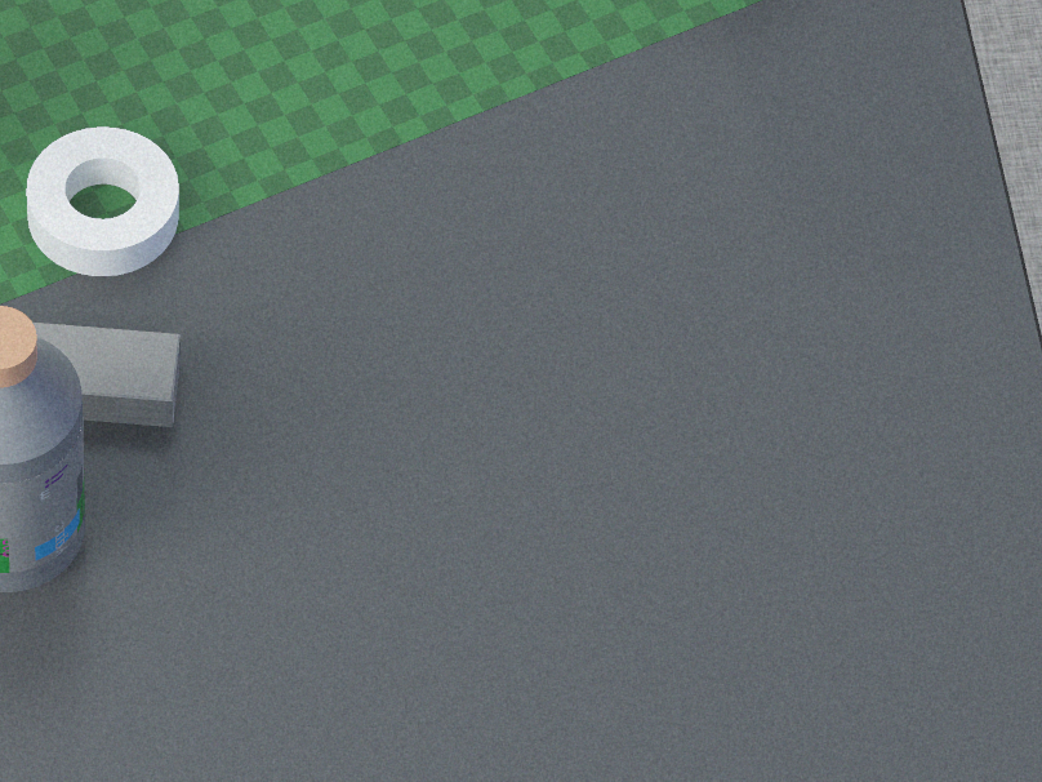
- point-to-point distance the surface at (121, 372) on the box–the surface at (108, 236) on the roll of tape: 0.07 meters
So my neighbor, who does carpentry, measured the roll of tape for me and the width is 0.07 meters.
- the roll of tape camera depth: 2.68 meters
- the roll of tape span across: 0.07 meters
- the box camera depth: 2.63 meters
